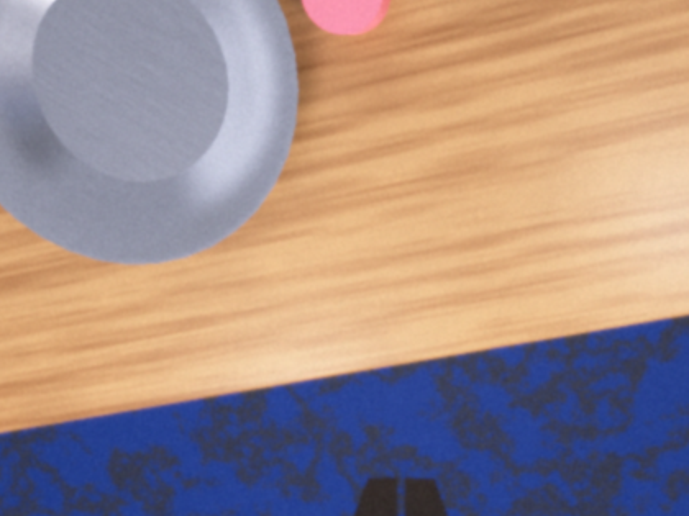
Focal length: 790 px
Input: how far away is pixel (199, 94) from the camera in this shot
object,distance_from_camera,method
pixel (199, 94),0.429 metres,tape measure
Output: 0.429 metres, going by the figure you gave.
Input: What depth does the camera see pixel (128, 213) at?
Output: That's 0.445 metres.
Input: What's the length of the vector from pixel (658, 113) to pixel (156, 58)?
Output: 0.262 metres
